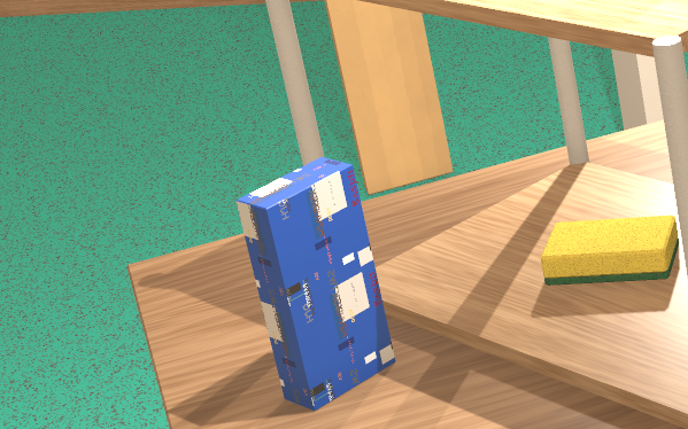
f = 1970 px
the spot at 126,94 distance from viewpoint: 5.1 meters
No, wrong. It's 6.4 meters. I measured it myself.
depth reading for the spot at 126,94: 6.4 meters
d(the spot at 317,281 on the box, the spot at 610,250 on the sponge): 0.3 meters
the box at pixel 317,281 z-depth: 1.9 meters
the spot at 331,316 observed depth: 1.9 meters
